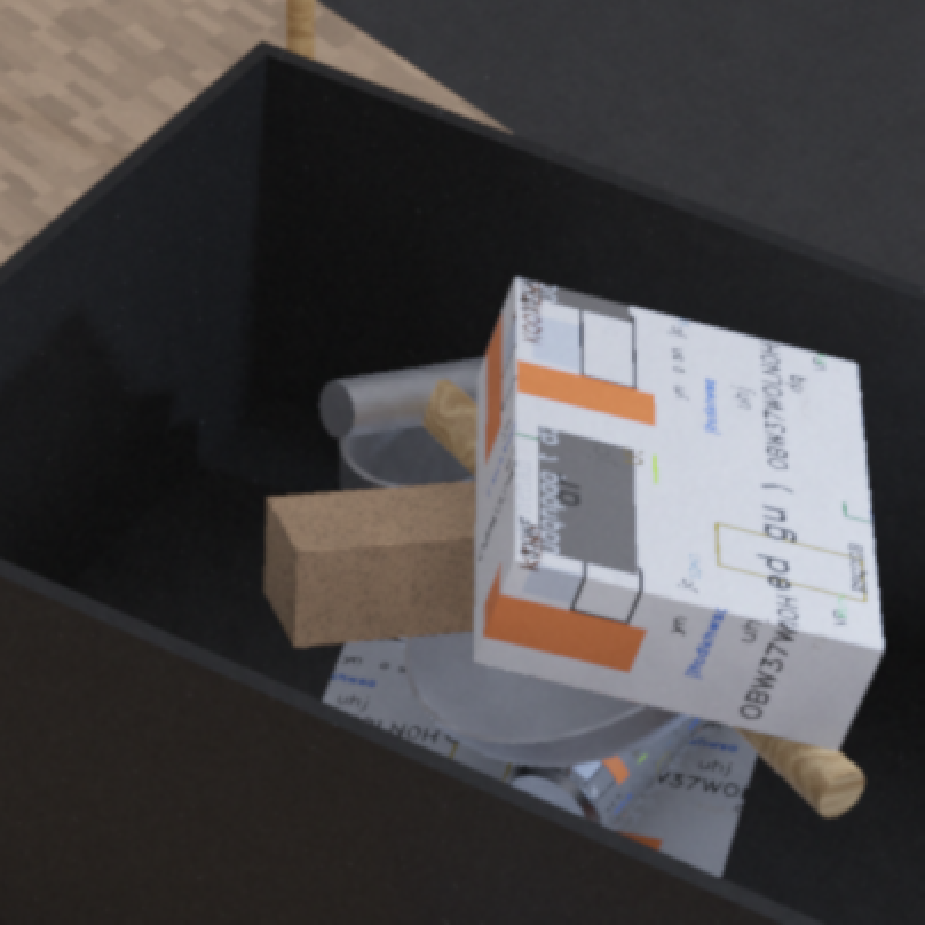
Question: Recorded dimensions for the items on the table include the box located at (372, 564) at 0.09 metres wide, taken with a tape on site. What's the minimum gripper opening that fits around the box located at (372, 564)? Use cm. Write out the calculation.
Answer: True span ~ 9.0 cm (given)
No estimate is needed, so the answer is 9.0 cm.
